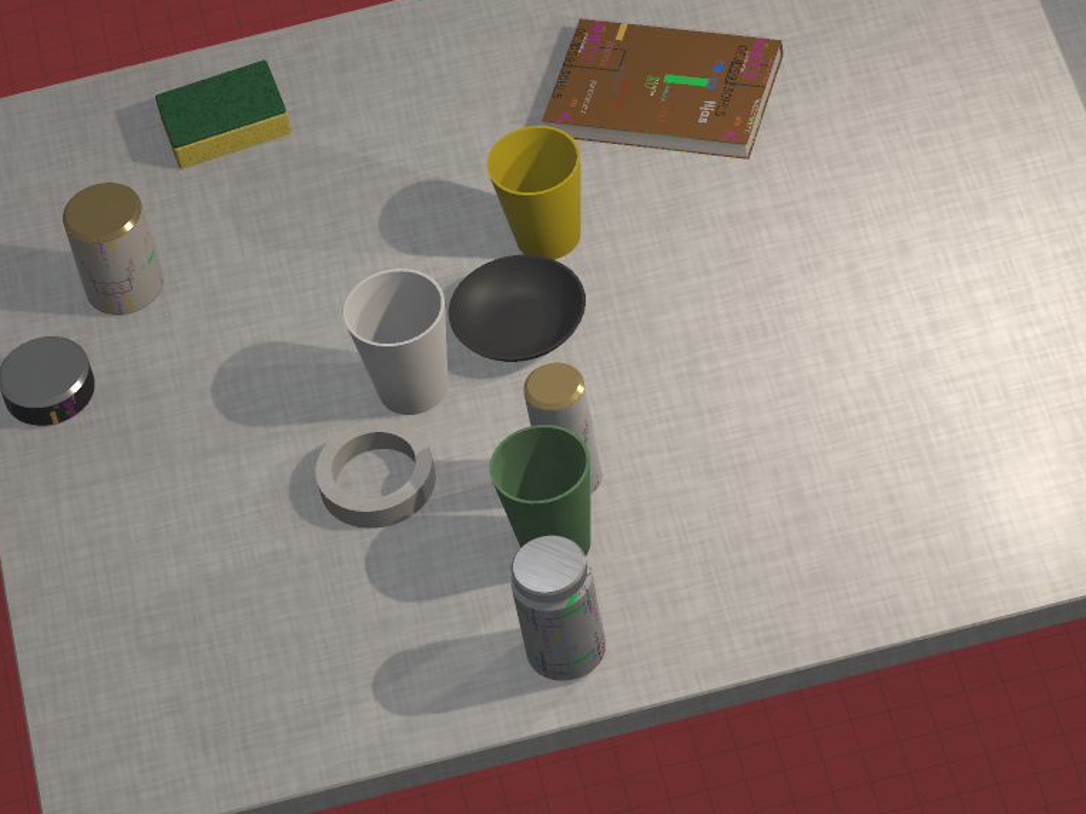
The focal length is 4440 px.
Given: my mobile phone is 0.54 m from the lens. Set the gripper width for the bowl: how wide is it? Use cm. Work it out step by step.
Distance from the camera: about 405.2 cm
Endpoints: (449, 308), (585, 308)
Size in pixels = 585 - 449 = 136 px
Physical size = distance from the camera * size in pixels / focal length = 405.2 * 136 / 4440 = 12.4 cm
